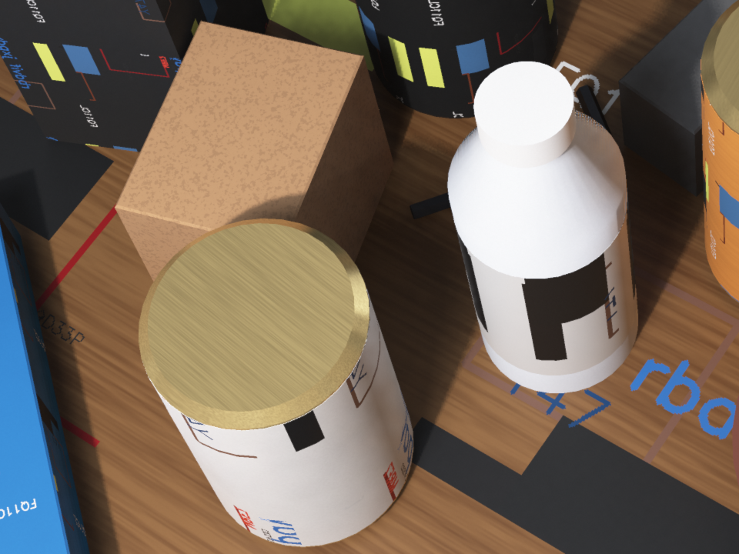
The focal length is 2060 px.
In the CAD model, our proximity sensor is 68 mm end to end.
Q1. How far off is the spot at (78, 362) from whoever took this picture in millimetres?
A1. 769

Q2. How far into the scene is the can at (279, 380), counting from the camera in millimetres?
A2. 628

